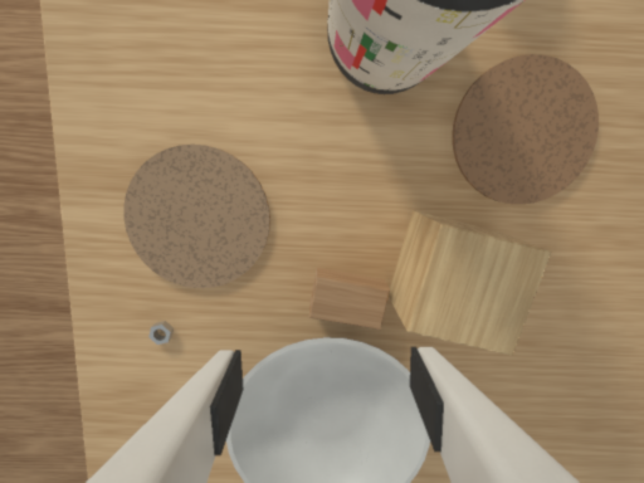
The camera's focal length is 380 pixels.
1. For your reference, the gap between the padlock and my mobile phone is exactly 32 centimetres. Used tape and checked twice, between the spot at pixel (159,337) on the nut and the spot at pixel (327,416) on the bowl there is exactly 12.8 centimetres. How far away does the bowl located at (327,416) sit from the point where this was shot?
27 centimetres
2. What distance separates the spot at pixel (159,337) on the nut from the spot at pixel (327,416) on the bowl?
12.8 centimetres
